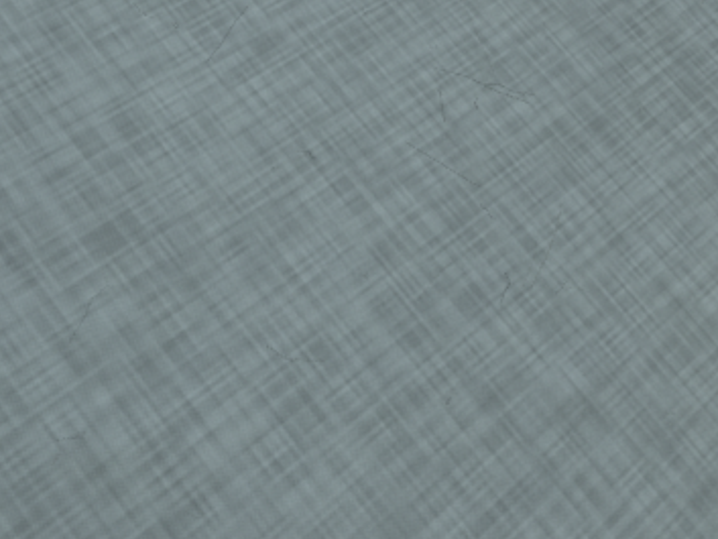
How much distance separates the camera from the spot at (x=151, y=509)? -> 10.4 inches
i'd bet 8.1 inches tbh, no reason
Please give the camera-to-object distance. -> 10.4 inches
